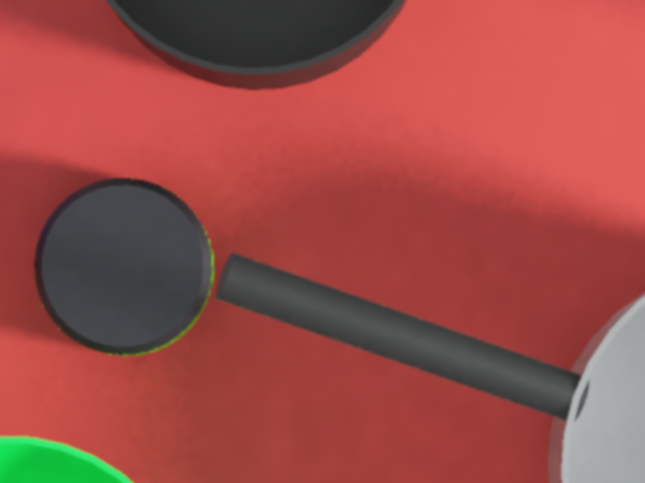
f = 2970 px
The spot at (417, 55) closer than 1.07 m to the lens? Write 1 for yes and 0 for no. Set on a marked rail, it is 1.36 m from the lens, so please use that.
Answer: 0.
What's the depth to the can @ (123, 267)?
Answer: 1.32 m.
